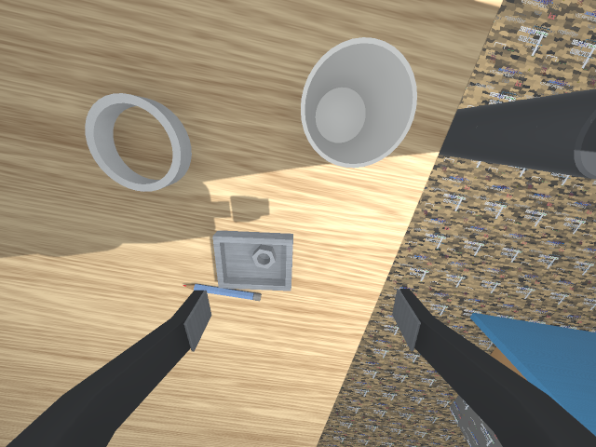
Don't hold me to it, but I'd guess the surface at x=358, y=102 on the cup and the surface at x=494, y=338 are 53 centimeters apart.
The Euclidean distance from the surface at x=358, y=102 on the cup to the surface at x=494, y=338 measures 150 centimeters.
